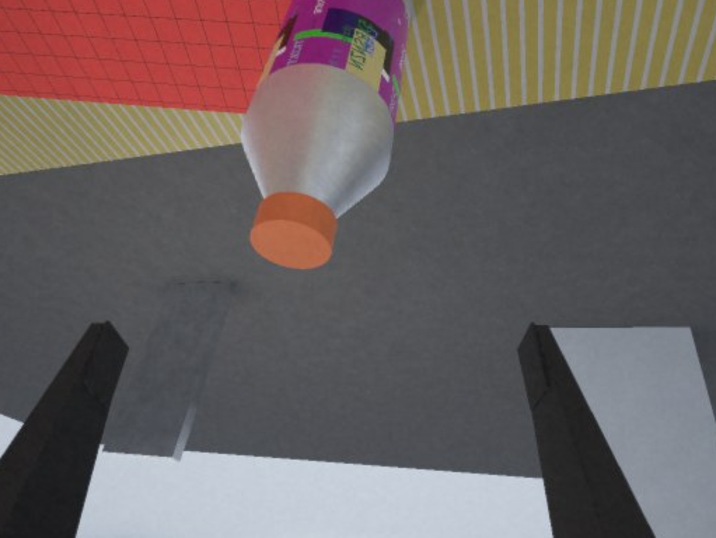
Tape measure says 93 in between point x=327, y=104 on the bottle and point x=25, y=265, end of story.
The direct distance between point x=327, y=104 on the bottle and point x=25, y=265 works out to 93 in.
